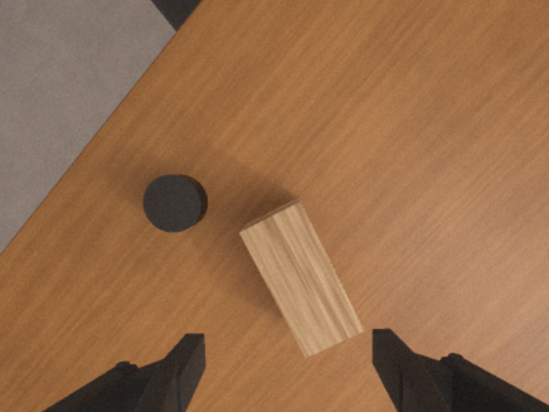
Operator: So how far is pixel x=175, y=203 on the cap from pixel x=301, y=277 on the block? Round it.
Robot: Straight-line distance, pixel x=175, y=203 on the cap to pixel x=301, y=277 on the block: 10 cm.
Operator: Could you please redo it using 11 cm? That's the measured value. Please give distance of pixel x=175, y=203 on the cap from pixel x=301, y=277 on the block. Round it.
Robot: The vector from pixel x=175, y=203 on the cap to pixel x=301, y=277 on the block has a length of 11 cm.
